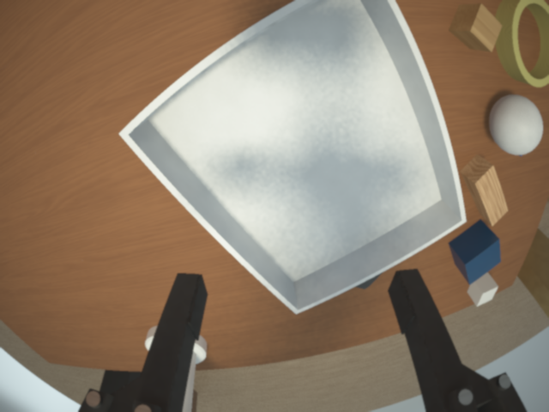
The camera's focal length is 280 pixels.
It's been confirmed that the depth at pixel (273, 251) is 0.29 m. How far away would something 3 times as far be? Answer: 0.87 m
